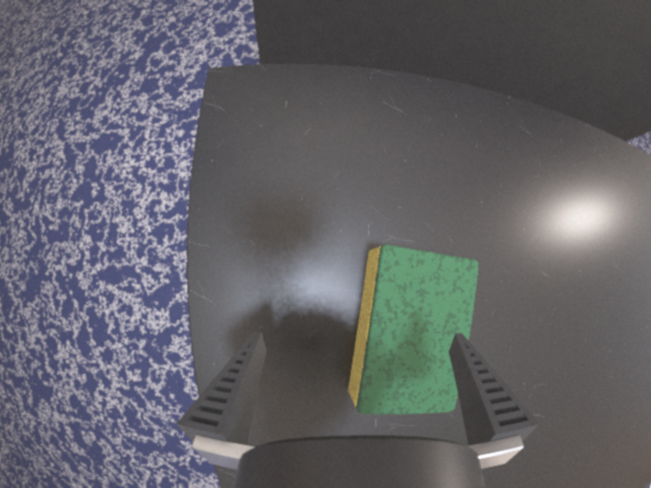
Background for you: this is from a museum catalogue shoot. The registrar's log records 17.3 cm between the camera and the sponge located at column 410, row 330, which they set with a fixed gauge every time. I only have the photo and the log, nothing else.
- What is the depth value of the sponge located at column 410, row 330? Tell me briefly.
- No need to estimate: it's 17.3 cm.
